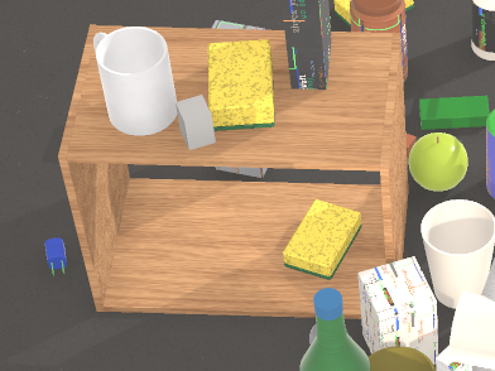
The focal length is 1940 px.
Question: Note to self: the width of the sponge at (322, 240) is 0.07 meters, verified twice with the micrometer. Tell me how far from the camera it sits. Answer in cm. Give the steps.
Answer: Real size = 7.0 cm (your figure)
Edge pixels: (299, 226), (345, 253)
Size in the image = sqrt((345 - 299)**2 + (253 - 226)**2) = 53 px
Depth = focal length * real size / size in the image = 1940 * 7.0 / 53 = 256.2 cm
